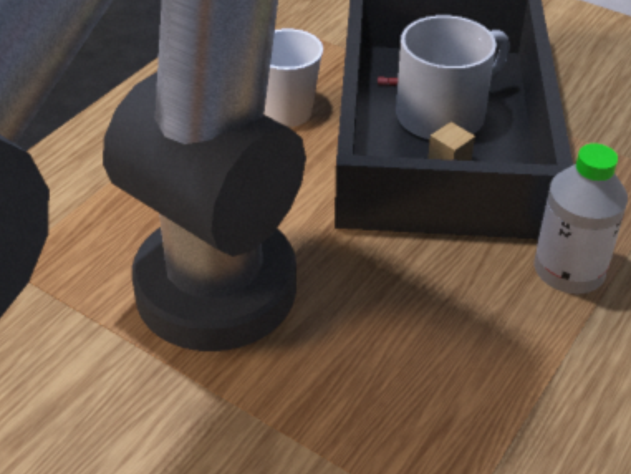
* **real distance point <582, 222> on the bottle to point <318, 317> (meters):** 0.223
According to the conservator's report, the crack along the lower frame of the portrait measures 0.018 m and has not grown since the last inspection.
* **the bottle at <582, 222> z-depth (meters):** 0.778
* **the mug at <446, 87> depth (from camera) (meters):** 0.918
